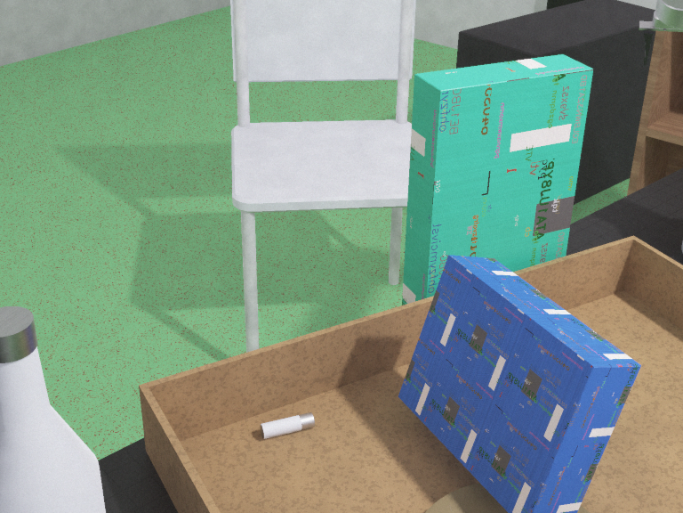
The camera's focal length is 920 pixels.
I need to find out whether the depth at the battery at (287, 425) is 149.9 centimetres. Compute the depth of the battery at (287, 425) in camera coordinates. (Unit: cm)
87.2 centimetres
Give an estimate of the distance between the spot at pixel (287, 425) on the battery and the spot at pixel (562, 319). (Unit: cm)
28.1 centimetres
